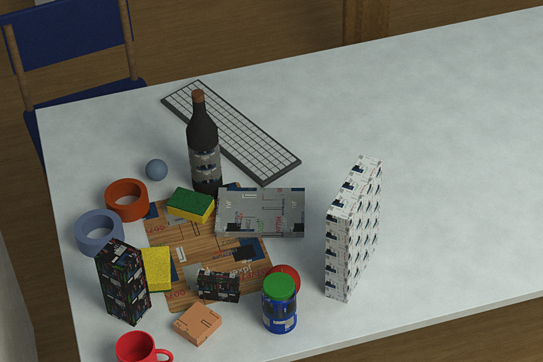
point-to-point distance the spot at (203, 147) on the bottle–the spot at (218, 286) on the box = 0.35 meters
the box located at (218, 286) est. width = 0.09 meters
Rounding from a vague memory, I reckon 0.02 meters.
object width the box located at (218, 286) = 0.09 meters
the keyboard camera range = 2.61 meters
